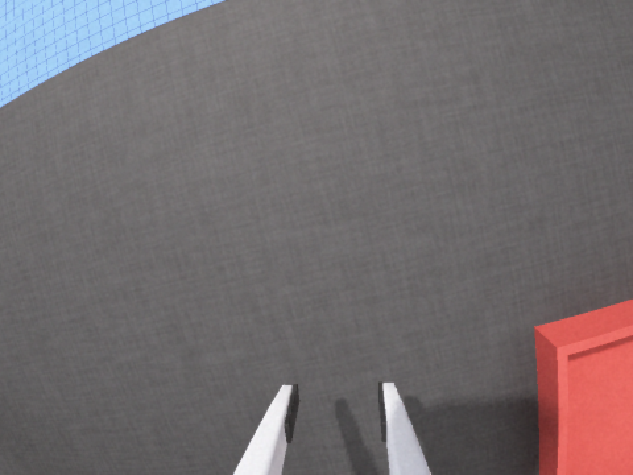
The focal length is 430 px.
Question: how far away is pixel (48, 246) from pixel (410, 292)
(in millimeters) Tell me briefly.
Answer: Approximately 214 mm.

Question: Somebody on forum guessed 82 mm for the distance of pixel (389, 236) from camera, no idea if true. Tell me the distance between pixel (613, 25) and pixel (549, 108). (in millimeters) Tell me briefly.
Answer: 69 mm or so.

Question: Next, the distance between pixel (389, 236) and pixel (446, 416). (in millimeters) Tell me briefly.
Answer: 107 mm or so.

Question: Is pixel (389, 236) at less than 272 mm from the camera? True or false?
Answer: true

